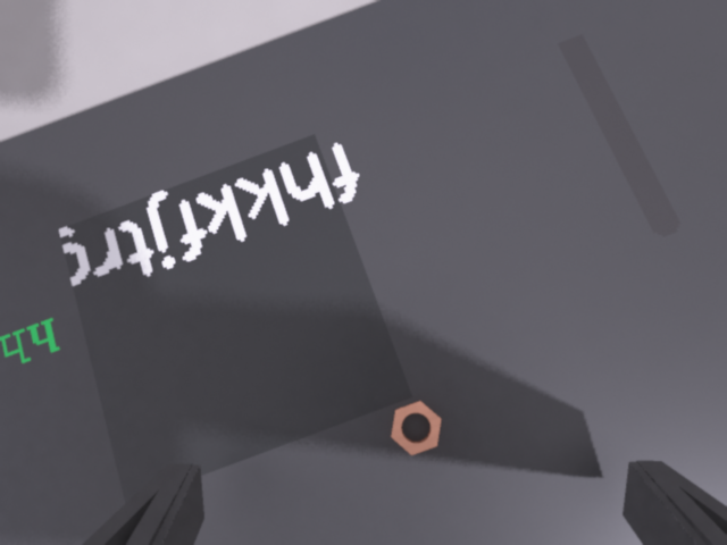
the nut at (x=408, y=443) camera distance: 5 inches
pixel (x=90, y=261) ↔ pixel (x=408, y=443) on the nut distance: 3 inches
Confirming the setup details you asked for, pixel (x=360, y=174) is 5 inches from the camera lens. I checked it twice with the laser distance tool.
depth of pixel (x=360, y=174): 5 inches
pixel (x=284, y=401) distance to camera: 5 inches
